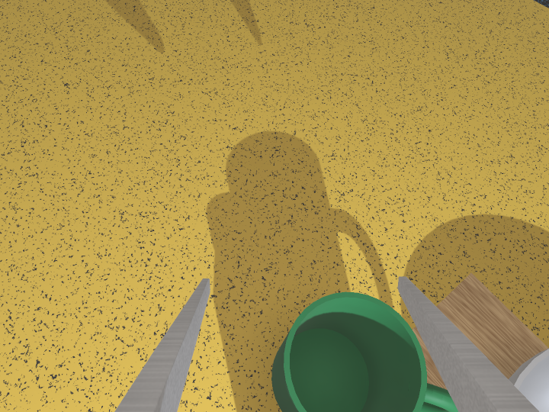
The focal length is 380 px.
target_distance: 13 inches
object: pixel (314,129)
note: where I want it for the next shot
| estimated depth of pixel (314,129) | 15 inches |
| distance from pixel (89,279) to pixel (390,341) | 9 inches |
